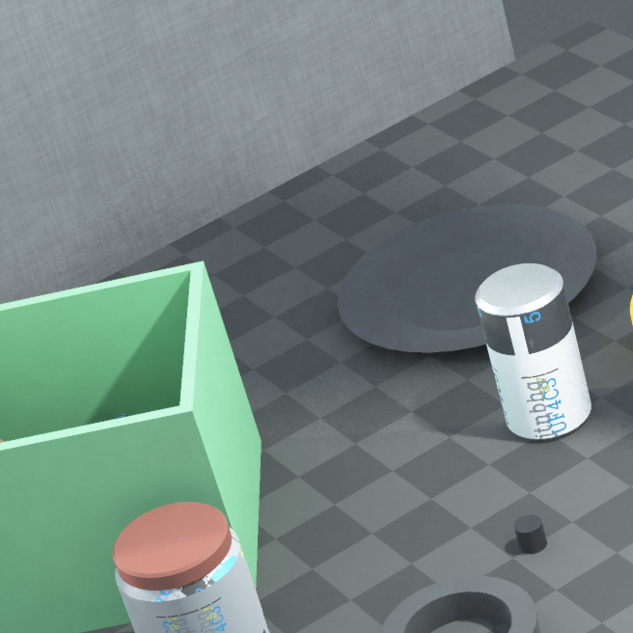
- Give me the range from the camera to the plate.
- 2.22 m
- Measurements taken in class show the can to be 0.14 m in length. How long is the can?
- 0.14 m
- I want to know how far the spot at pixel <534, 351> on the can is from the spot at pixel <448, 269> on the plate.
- 0.3 m
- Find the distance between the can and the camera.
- 2.03 m
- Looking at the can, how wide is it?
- 0.07 m
